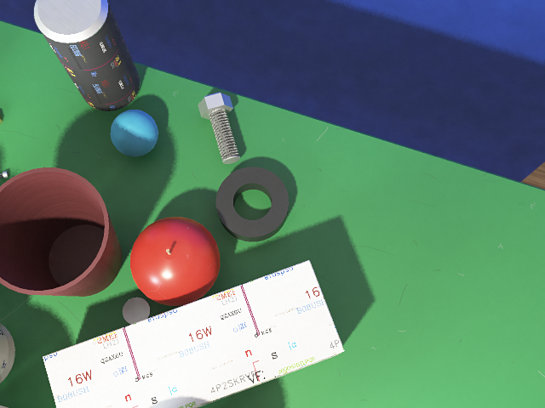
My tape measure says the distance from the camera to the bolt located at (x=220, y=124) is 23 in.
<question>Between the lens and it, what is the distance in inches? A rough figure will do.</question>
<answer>23 in</answer>
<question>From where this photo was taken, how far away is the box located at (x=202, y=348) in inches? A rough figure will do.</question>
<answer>19 in</answer>
